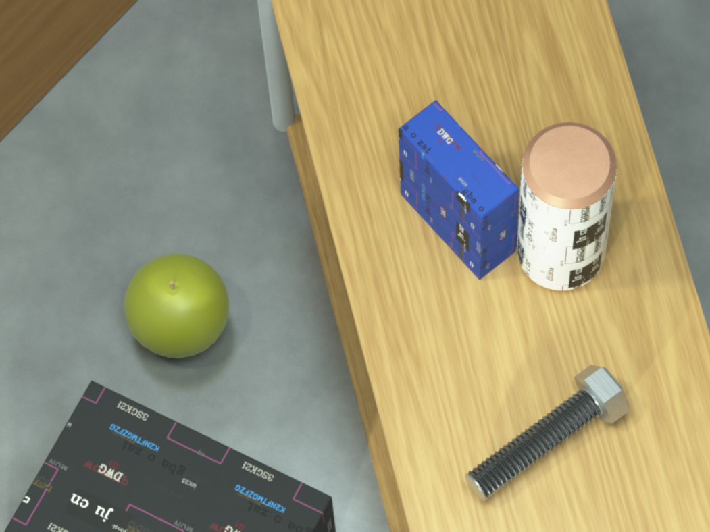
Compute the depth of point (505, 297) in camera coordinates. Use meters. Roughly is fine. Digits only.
1.8
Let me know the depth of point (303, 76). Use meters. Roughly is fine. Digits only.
1.8
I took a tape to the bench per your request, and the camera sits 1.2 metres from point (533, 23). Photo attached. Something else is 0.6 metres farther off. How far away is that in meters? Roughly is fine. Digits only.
1.8
